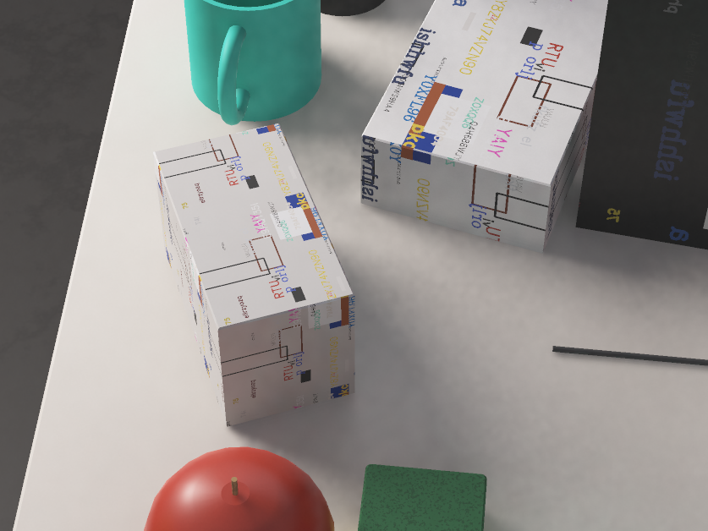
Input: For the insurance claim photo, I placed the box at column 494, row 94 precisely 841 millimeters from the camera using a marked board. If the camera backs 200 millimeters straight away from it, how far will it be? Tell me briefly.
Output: That would be 1041 millimeters.
